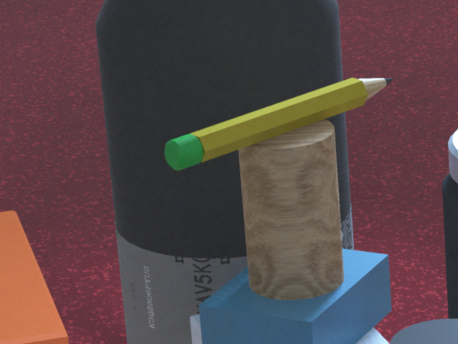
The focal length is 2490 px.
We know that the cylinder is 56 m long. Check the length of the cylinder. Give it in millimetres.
Roughly 56 mm. The 56 m figure must have the wrong number or unit.

